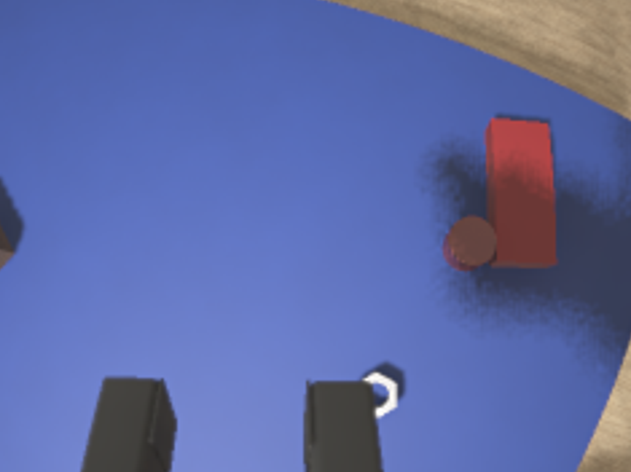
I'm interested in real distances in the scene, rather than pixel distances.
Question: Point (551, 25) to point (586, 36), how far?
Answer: 11 cm

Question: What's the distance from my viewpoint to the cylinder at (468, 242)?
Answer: 29.4 cm

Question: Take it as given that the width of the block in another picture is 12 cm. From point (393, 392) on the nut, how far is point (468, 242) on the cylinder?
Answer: 10.5 cm

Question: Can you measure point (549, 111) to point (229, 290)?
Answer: 27 cm

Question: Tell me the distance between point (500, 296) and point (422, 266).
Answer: 5.7 cm

